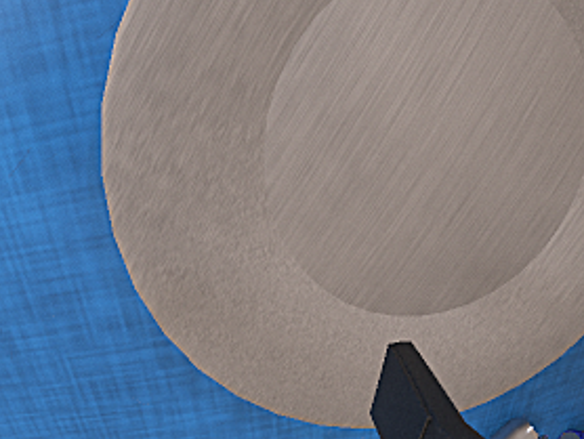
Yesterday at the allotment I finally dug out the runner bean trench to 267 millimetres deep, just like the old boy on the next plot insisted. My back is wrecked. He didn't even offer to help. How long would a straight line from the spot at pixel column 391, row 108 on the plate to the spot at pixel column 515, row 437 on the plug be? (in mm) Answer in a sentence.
I get 200 millimetres.
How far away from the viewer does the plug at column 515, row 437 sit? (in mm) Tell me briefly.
Maybe 272 millimetres.
